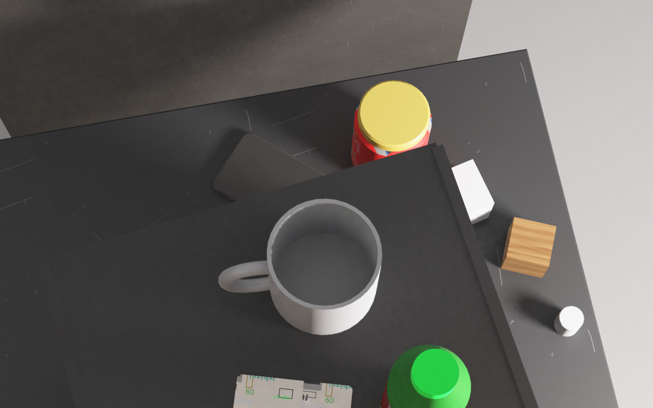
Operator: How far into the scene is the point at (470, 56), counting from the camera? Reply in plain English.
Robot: The range from the camera to the point at (470, 56) is 245.1 centimetres.
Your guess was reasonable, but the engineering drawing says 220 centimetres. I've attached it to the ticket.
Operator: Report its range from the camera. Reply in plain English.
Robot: The range from the camera to the point at (470, 56) is 220 centimetres.
